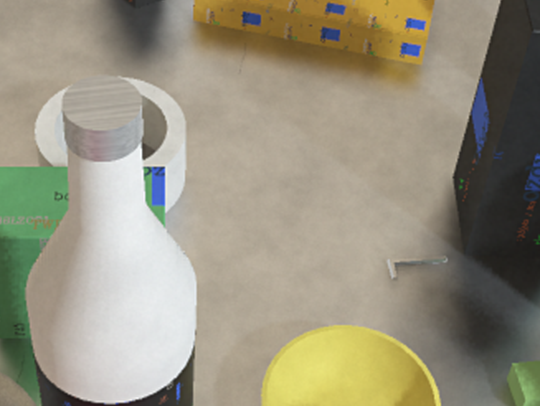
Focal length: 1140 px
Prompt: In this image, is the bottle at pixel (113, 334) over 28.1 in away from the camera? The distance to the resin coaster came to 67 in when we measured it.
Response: No

